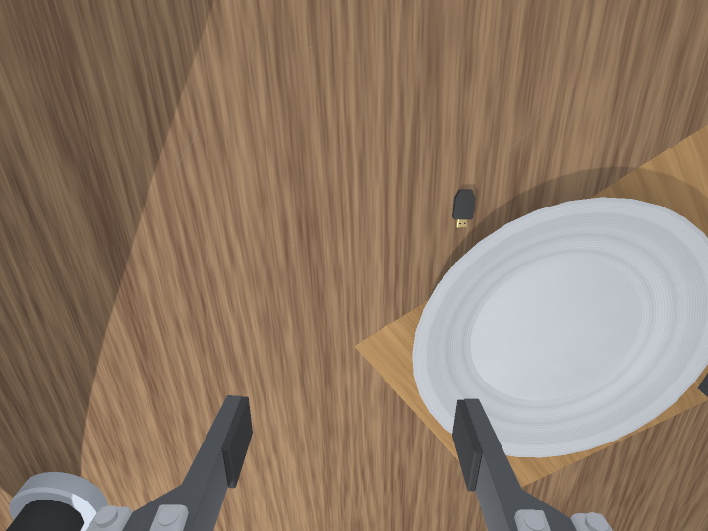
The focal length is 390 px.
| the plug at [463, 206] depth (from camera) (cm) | 29.9 |
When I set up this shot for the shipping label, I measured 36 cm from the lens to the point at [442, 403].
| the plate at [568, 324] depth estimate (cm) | 34.5 |
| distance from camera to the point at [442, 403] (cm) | 36 |
